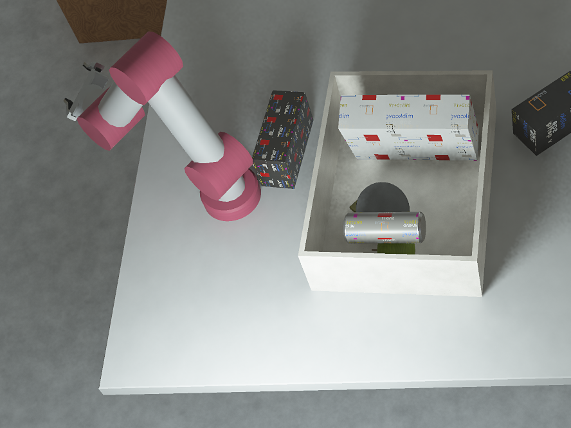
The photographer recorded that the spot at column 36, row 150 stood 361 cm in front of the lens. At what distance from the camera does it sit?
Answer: In camera coordinates, the spot at column 36, row 150 has a depth of 361 cm.
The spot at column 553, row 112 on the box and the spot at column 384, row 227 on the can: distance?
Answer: Between the spot at column 553, row 112 on the box and the spot at column 384, row 227 on the can, the distance is 39 cm.
